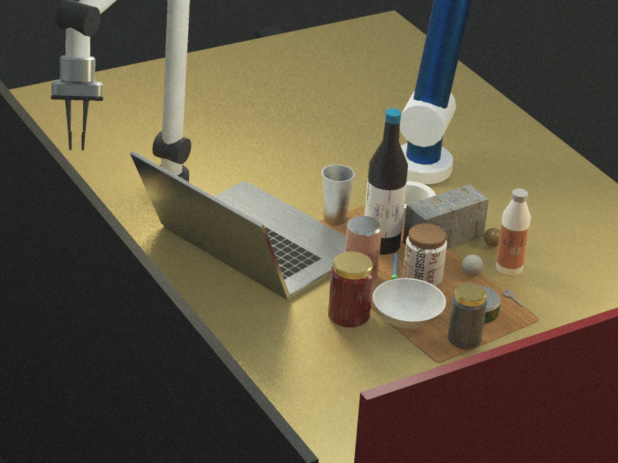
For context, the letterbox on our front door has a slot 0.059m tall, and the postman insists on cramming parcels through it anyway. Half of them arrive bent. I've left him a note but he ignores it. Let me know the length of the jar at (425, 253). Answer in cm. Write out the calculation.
Distance from the camera ≈ 320.5 cm
Endpoints: (422, 280), (428, 224)
Size in the image = sqrt((428 - 422)^2 + (280 - 224)^2) = 56 px
Focal length ≈ 1680 px
Physical size = distance from the camera * size in the image / focal length = 320.5 * 56 / 1680 = 10.7 cm
